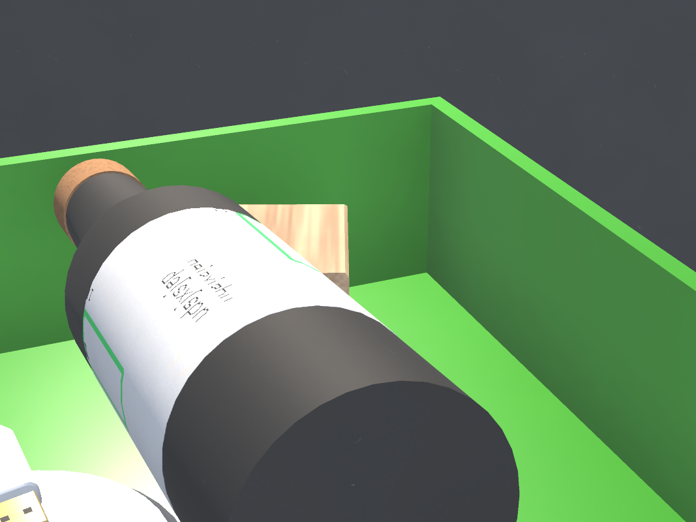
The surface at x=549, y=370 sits 443 millimeters from the camera.
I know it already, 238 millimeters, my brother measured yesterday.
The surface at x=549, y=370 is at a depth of 238 millimeters.
